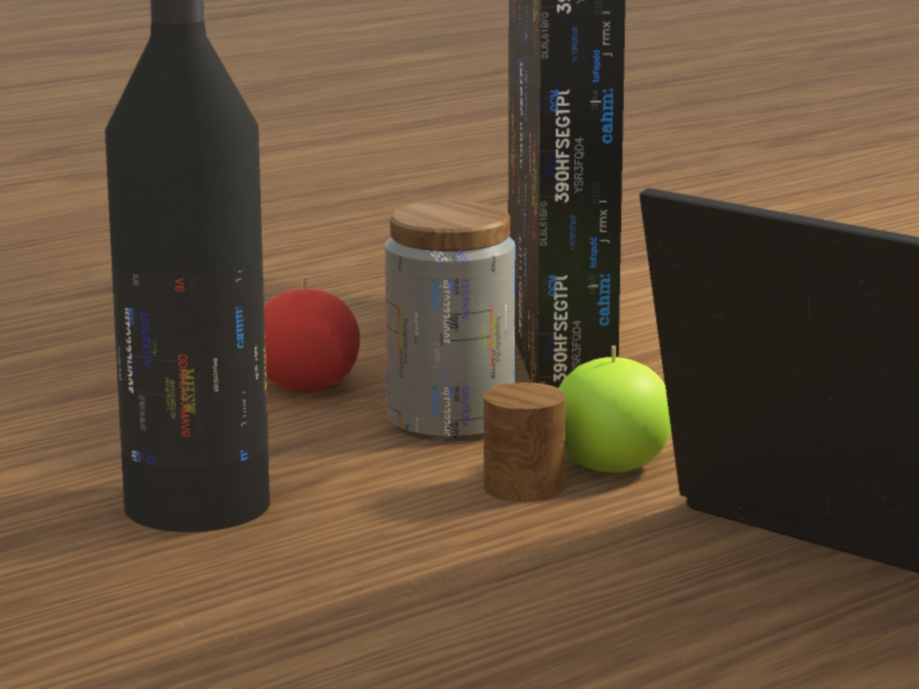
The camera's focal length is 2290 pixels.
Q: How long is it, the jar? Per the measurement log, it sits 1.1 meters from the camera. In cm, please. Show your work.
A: Distance = 110.0 cm (from the question)
Edge pixels: (449, 201), (449, 440)
Size in the image = 440 − 201 = 239 px
True size = distance × size in the image ÷ focal length = 110.0 × 239 ÷ 2290 = 11.5 cm
